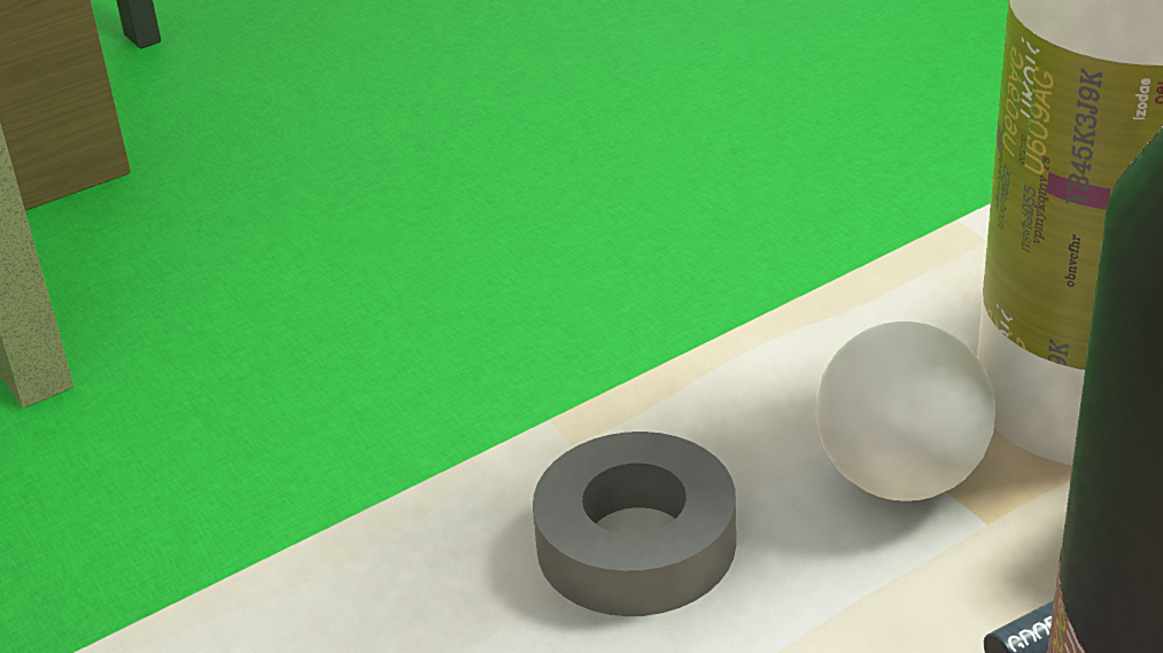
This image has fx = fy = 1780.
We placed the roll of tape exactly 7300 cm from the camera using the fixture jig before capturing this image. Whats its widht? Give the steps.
7300 cm can't be right, so I'll go by the picture.
Depth ≈ 53.7 cm
Edge pixels: (534, 523), (735, 523)
Apparent span = 735 − 534 = 201 px
Actual span = depth × apparent span / focal length = 53.7 × 201 / 1780 = 6.1 cm
